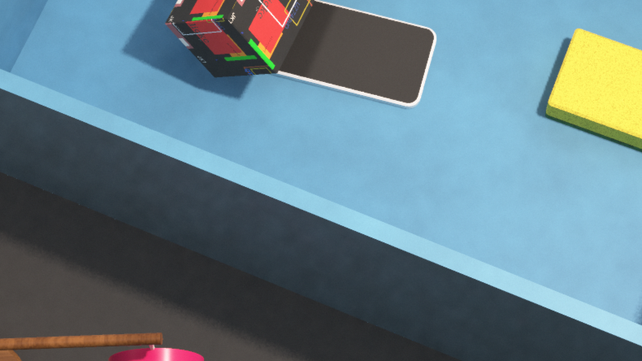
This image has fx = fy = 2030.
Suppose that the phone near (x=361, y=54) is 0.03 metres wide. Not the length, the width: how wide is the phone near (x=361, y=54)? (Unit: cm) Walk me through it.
Real span = 3.0 cm (your figure)
There's nothing to calculate: the width is 3.0 cm.
